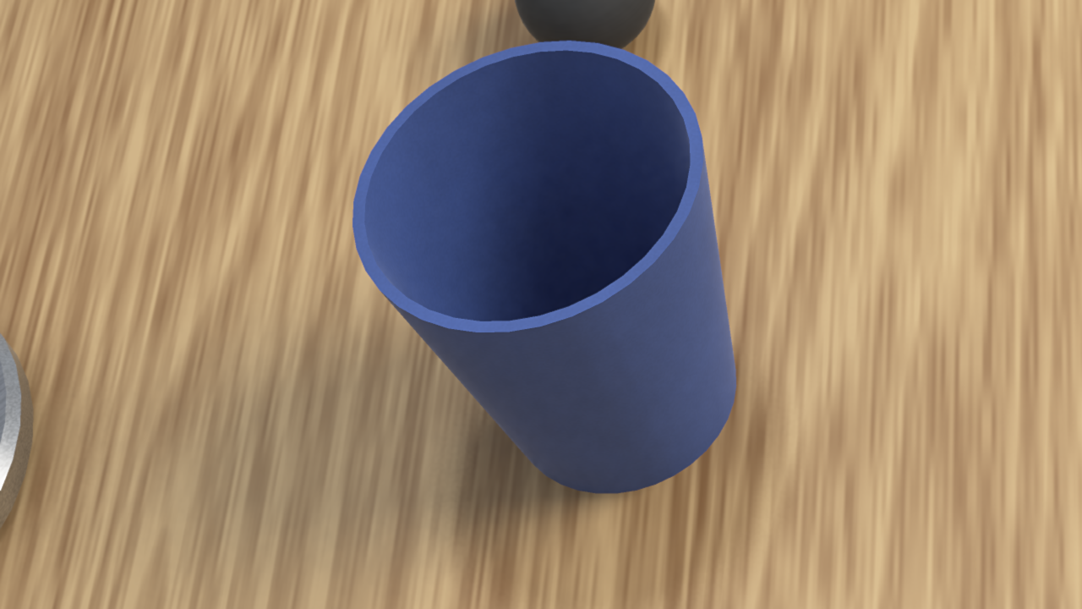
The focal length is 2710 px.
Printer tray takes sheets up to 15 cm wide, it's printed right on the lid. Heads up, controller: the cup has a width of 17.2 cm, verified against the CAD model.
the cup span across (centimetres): 17.2
